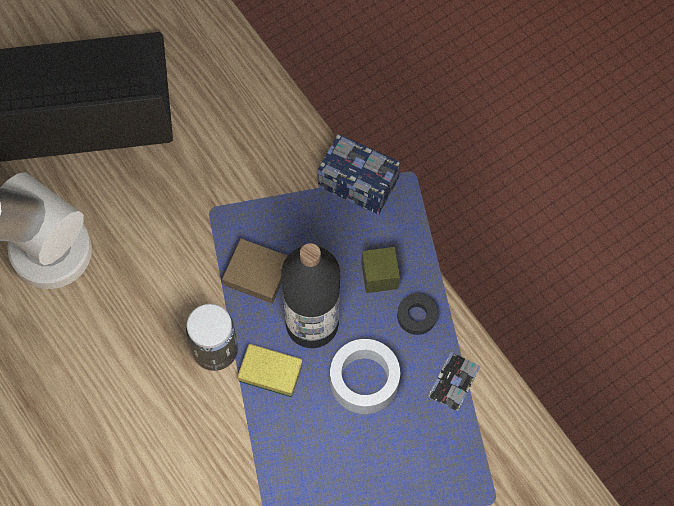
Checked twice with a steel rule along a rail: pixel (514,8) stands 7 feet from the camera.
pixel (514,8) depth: 7 feet
